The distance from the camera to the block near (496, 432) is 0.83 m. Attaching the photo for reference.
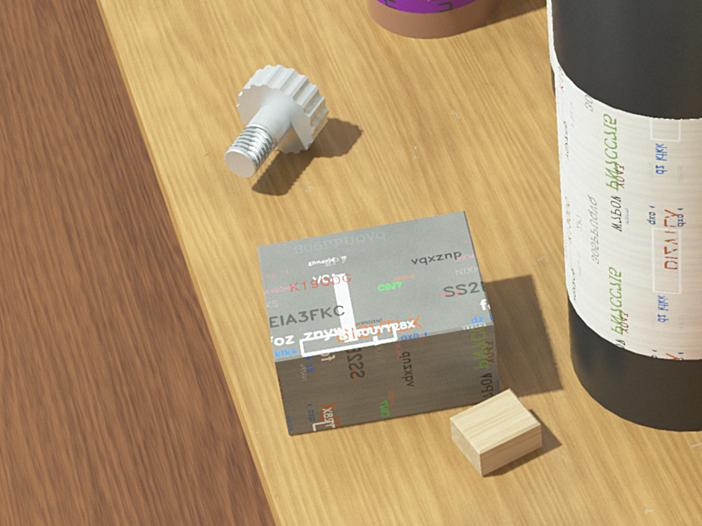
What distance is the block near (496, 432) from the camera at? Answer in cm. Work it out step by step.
Distance from the camera: about 83.0 cm (your figure)
No estimate is needed, so the answer is 83.0 cm.
